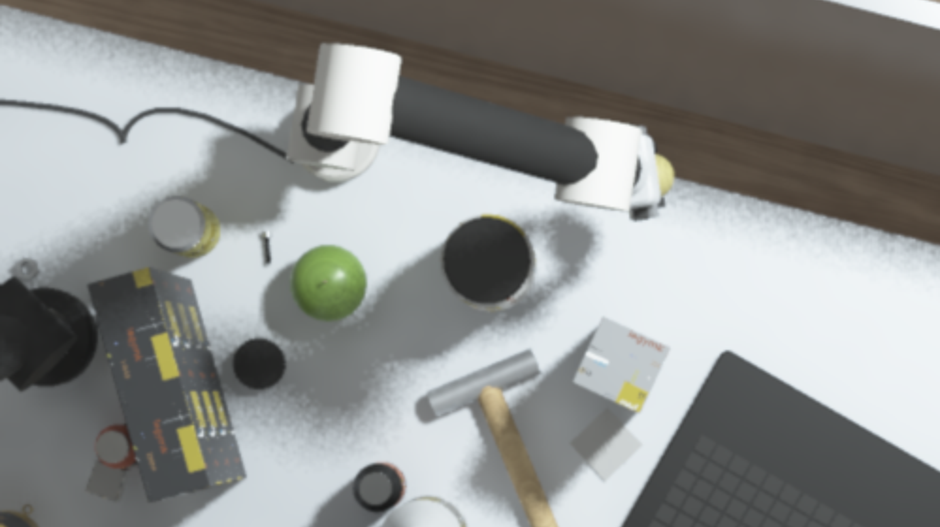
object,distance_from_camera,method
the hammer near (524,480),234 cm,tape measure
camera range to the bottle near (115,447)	228 cm
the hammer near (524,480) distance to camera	234 cm
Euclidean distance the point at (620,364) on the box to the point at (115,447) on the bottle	36 cm
